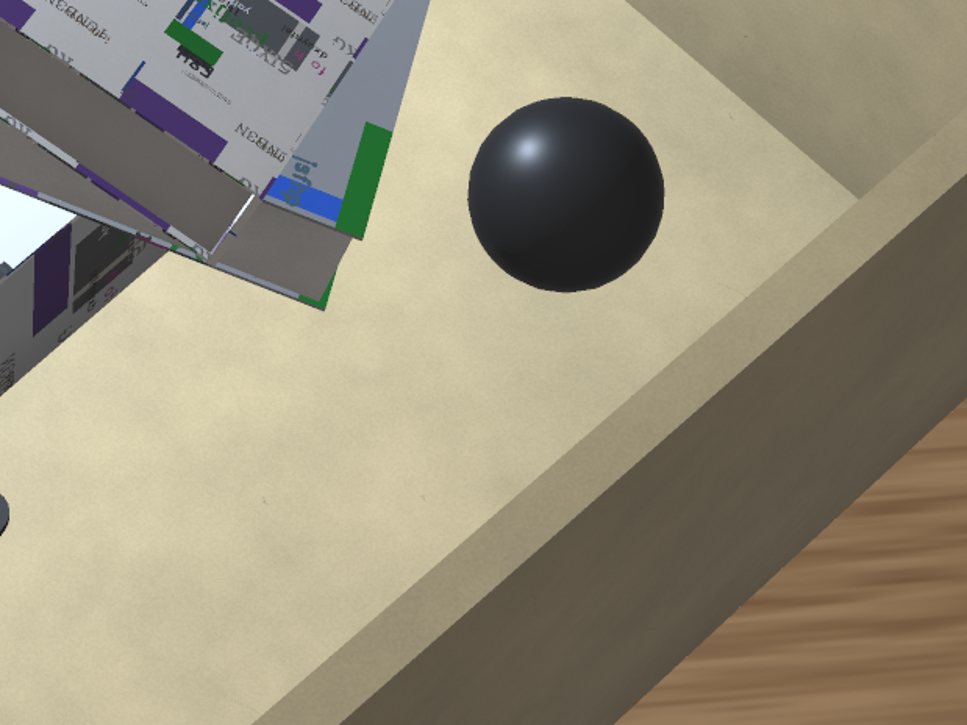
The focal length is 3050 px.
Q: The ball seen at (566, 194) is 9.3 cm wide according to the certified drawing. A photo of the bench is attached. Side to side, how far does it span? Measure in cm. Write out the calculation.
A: True size ~ 9.3 cm (as stated)
There's nothing to calculate: the width is 9.3 cm.
